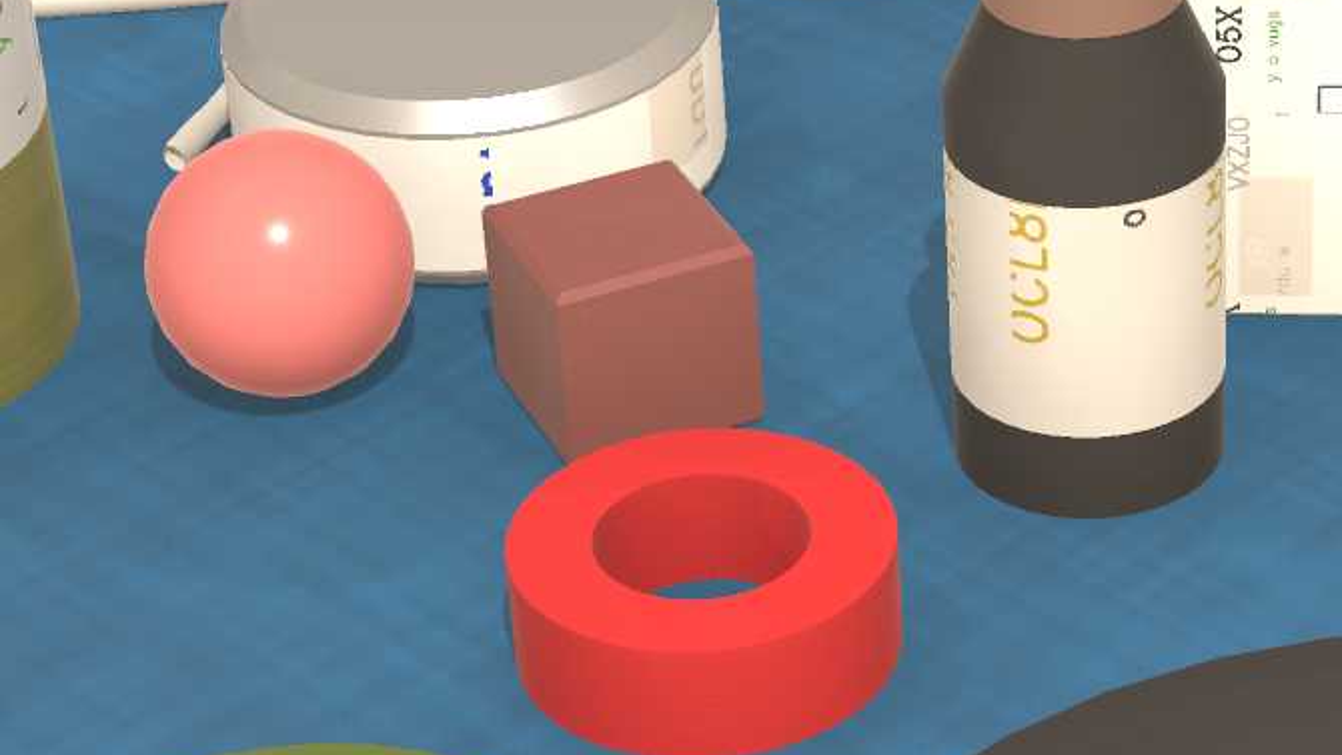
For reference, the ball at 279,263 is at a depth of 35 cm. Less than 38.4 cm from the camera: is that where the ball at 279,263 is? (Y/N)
Y.
